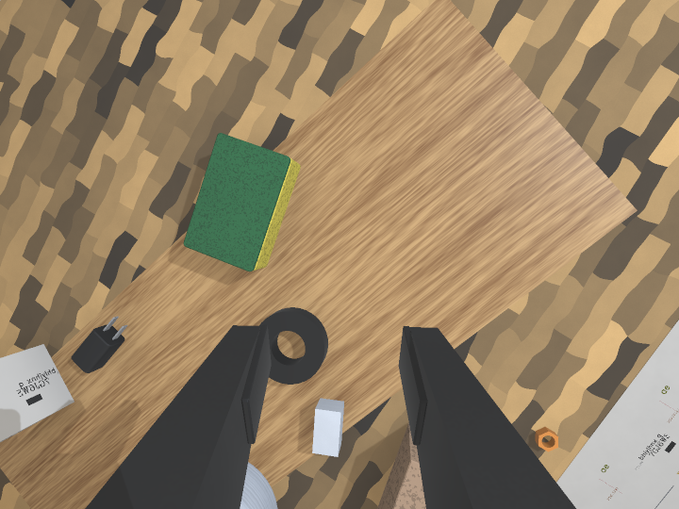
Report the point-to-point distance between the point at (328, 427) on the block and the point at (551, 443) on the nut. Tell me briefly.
Roughly 196 mm in a straight line.

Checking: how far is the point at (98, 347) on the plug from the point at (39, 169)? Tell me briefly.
Roughly 196 mm in a straight line.

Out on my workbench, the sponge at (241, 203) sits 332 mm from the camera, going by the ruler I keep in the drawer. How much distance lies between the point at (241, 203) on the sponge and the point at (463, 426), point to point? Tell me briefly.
296 mm

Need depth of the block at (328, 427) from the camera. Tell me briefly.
Depth: 352 mm.

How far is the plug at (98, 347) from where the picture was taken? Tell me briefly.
It's 378 mm away.

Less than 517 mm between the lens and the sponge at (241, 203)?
Yes.

